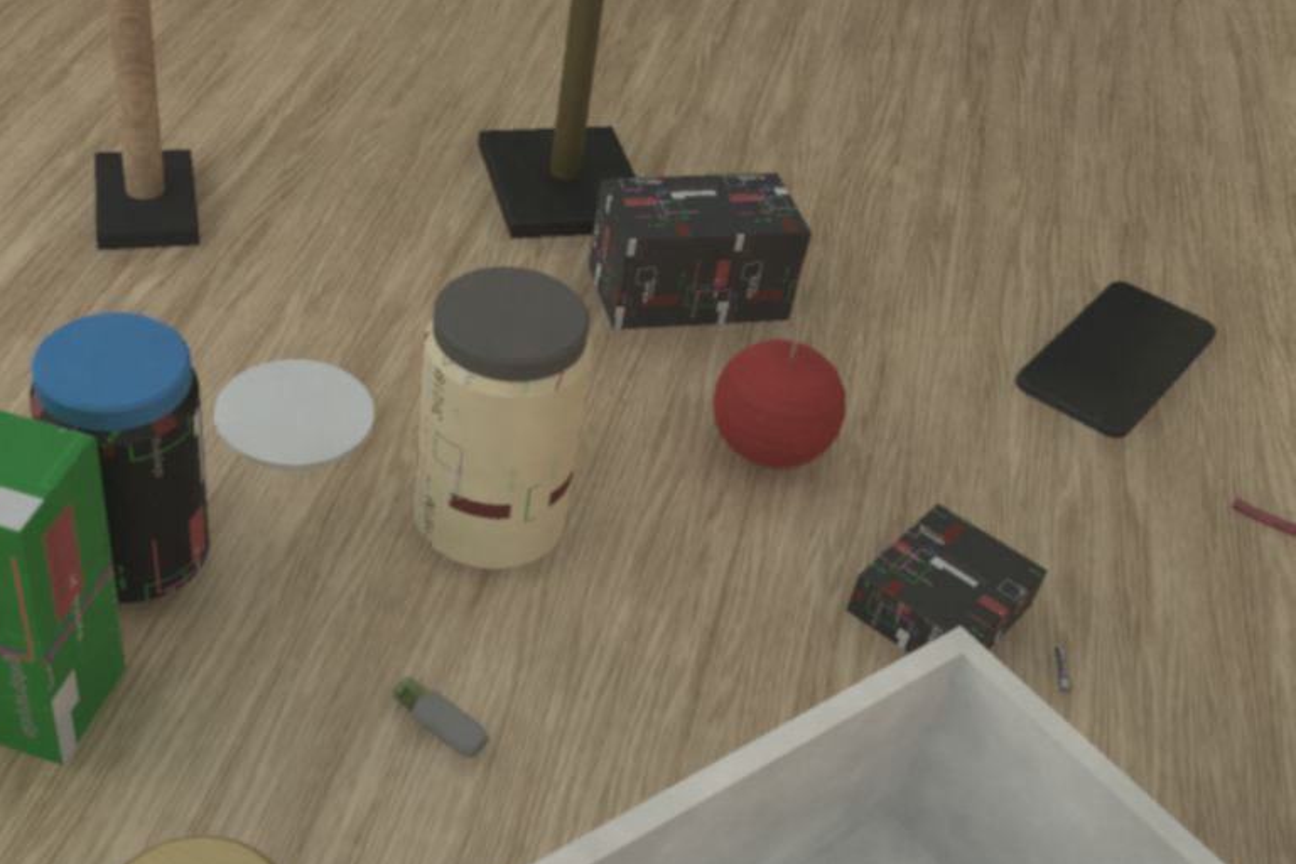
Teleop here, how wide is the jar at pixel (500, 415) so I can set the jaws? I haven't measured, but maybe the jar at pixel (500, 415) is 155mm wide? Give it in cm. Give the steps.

Depth ≈ 76.4 cm
Endpoints: (421, 412), (580, 422)
Apparent size = √((580 - 421)² + (422 - 412)²) = 159 px
Focal length ≈ 1530 px
Actual size = depth · apparent size / focal length = 76.4 · 159 / 1530 = 7.9 cm
